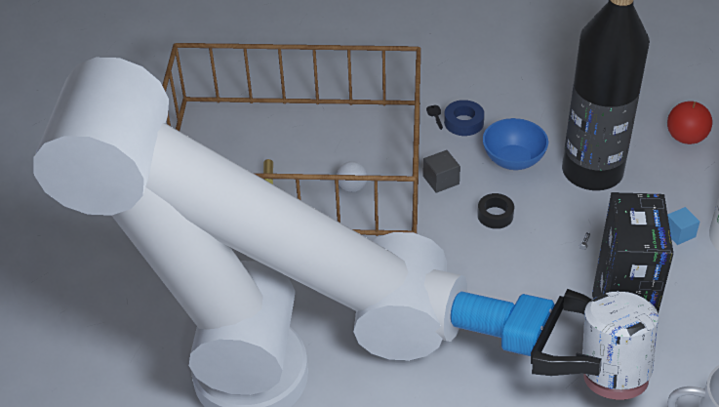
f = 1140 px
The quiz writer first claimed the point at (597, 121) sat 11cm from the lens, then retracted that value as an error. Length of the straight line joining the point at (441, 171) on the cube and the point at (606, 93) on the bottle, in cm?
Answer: 25.1
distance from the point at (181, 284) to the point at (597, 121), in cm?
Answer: 61.4
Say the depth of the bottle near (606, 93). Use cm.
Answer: 146.5
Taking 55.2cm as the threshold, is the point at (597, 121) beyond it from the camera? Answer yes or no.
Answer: yes
